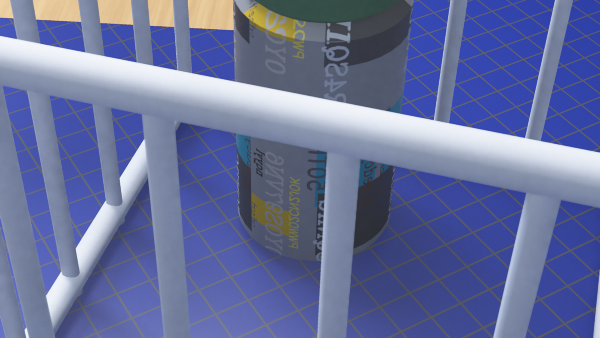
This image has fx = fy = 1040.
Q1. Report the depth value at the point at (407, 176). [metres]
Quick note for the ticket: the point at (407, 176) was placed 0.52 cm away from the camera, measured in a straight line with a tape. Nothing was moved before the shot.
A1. Roughly 0.521 m. The 0.52 cm figure must have the wrong number or unit.

